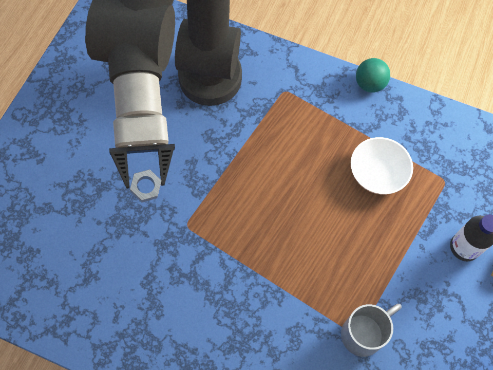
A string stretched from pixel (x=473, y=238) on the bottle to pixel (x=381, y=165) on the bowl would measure 22.8 cm.
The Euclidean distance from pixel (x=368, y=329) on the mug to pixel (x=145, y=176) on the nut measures 48.2 cm.
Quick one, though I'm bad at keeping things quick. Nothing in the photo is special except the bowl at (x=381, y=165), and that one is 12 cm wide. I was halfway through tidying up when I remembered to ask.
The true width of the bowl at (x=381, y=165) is 12 cm.
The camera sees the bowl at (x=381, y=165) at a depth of 130.6 cm.
